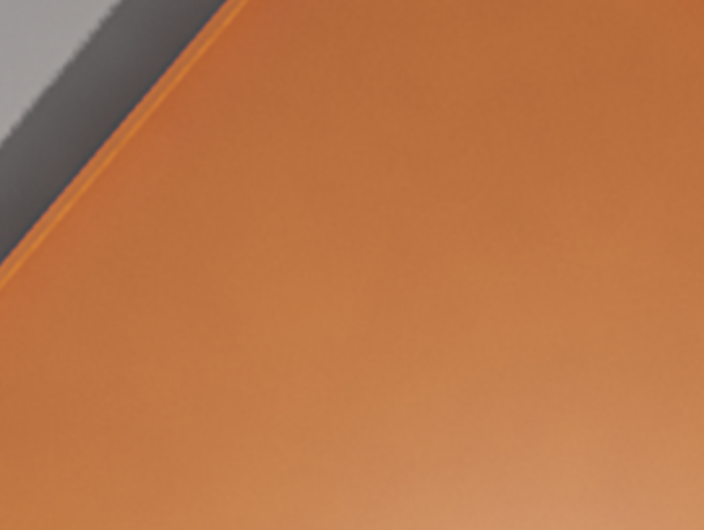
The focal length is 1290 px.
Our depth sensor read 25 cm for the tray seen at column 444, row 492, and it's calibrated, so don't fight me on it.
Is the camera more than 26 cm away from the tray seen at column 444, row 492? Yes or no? no
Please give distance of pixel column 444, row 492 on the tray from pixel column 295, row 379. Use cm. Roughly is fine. 4 cm
